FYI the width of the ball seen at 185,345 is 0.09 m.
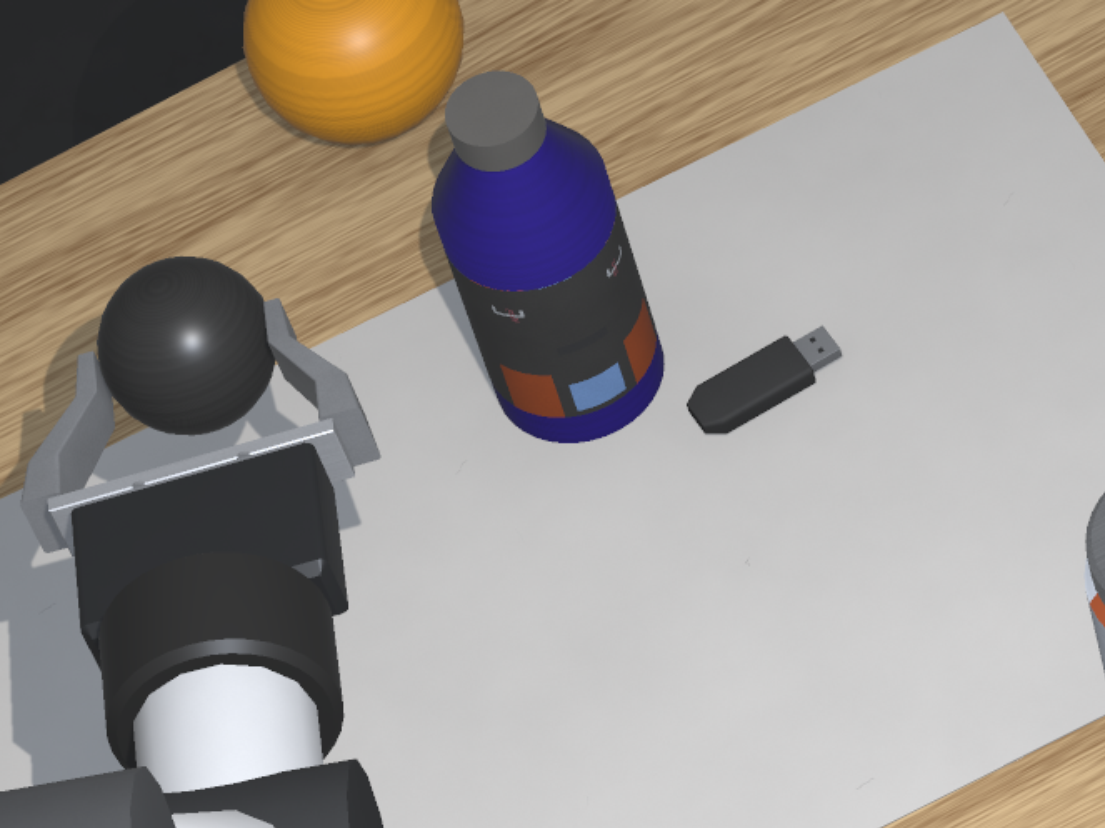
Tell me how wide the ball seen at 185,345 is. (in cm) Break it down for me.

Physical span ≈ 9.0 cm (your figure)
No estimate is needed, so the answer is 9.0 cm.
